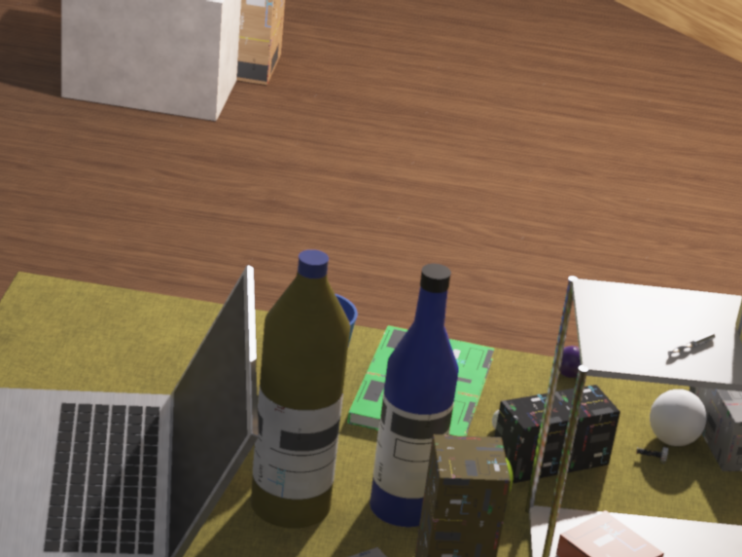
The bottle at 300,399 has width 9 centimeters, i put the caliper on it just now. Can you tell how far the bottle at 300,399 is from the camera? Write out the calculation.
True size = 9.0 cm (from the question)
Edges: (259, 384), (342, 393)
Size in the image = √((342 − 259)² + (393 − 384)²) = 83 px
Focal length ≈ 1780 px
Depth = focal length × true size ÷ size in the image = 1780 × 9.0 ÷ 83 = 193.0 cm
